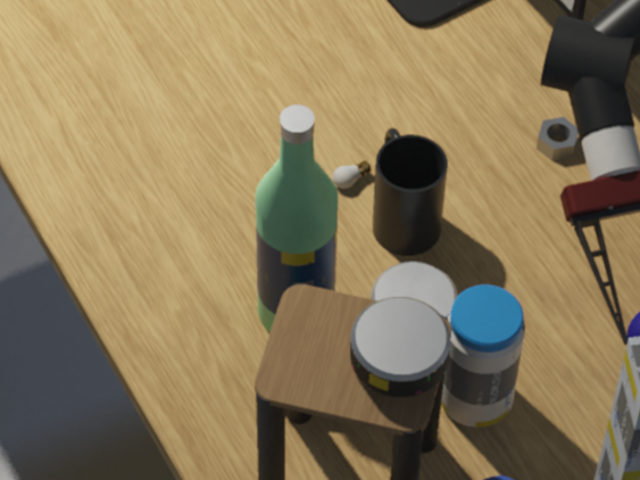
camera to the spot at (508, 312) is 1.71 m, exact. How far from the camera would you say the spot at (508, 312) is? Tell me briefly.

From what you told me, 1.71 m.

